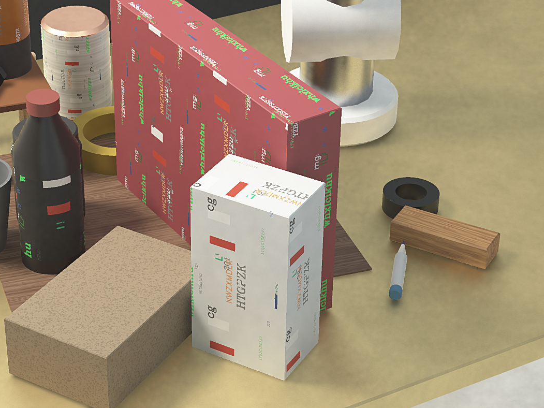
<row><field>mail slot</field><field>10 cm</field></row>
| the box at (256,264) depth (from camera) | 125 cm |
